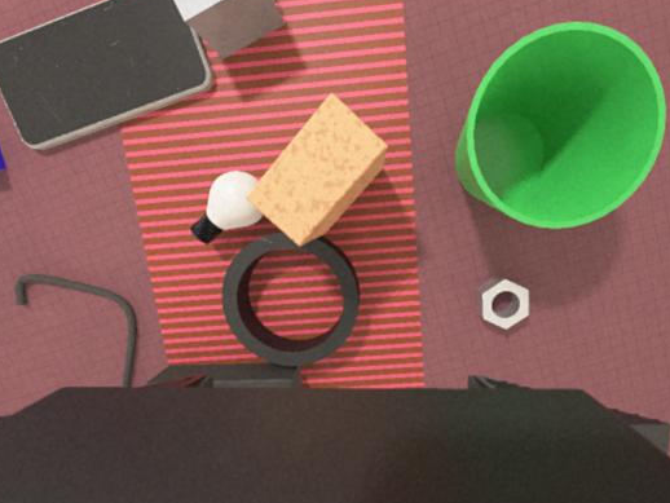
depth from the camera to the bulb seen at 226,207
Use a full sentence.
The bulb seen at 226,207 sits 229 millimeters from the camera.

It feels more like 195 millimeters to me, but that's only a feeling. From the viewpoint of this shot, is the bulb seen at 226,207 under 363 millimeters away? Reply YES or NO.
YES

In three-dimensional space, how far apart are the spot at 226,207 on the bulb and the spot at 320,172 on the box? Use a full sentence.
The vector from the spot at 226,207 on the bulb to the spot at 320,172 on the box has a length of 88 millimeters.

